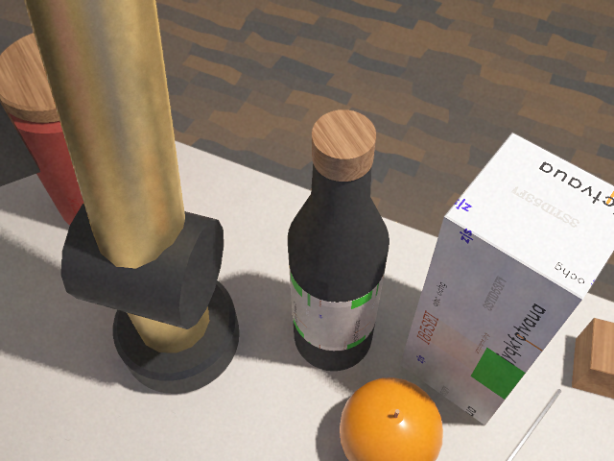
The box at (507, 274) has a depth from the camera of 31.5 centimeters.
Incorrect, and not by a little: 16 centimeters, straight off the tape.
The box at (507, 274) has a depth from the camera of 16 centimeters.
